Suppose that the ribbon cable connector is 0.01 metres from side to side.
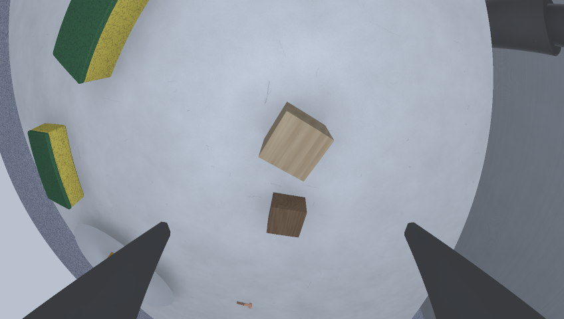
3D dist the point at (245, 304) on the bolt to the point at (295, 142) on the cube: 0.28 metres
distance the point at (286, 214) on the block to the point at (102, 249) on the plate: 0.35 metres
